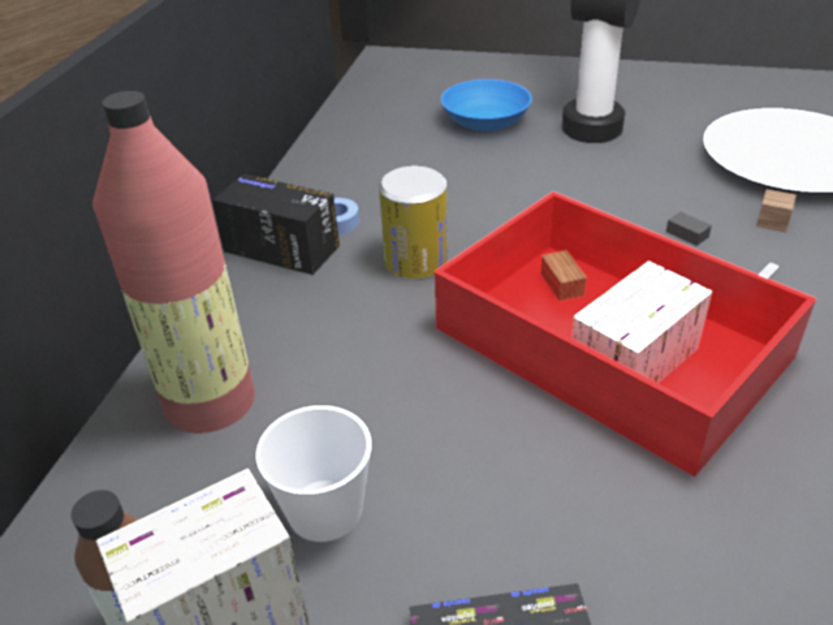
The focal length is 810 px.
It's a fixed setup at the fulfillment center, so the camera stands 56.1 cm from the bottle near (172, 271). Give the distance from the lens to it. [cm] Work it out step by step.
Depth = 56.1 cm, as given
No estimate is needed, so the answer is 56.1 cm.
